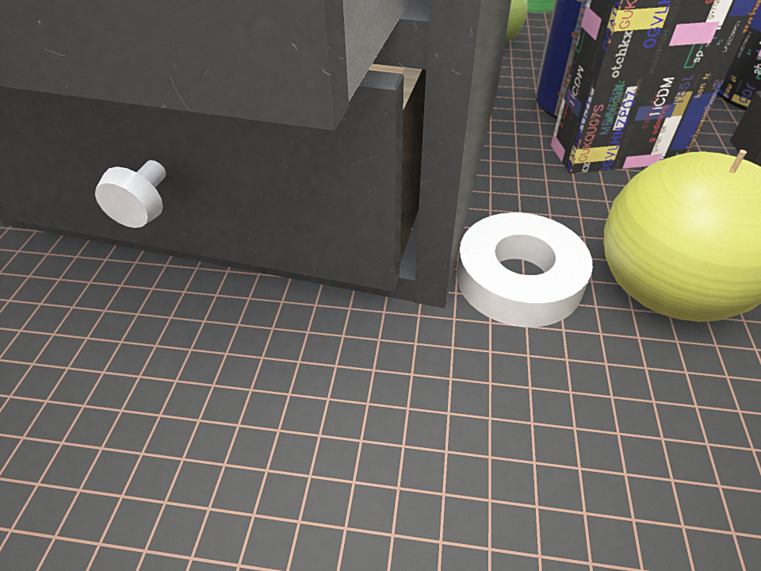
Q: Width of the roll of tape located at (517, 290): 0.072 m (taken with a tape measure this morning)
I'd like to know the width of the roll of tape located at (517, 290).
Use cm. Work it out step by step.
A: Actual size = 7.2 cm (as stated)
No estimate is needed, so the answer is 7.2 cm.
